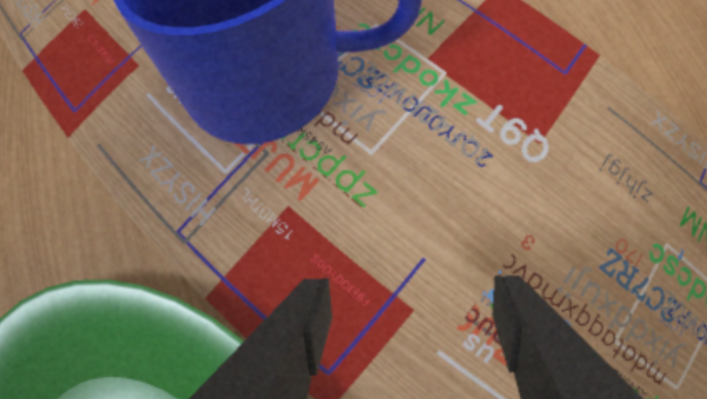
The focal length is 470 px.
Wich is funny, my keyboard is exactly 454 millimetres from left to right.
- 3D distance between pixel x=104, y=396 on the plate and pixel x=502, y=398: 176 millimetres
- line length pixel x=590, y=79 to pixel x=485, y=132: 73 millimetres
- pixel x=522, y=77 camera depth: 226 millimetres
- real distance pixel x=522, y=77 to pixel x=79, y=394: 269 millimetres
